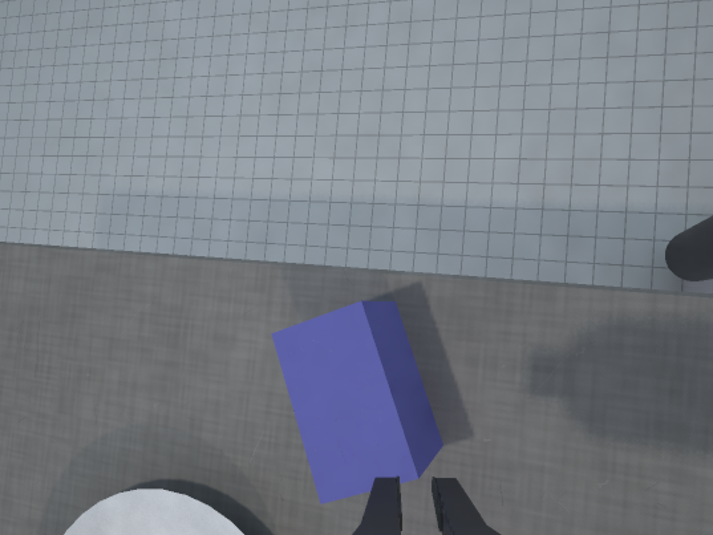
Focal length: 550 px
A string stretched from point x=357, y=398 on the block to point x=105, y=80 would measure 1442 millimetres.
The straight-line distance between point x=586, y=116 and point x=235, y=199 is 758 millimetres.
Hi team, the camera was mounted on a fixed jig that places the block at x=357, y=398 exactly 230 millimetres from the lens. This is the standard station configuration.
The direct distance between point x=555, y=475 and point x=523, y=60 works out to 983 millimetres.
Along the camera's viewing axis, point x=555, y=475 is 253 millimetres out.
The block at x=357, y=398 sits 230 millimetres from the camera.
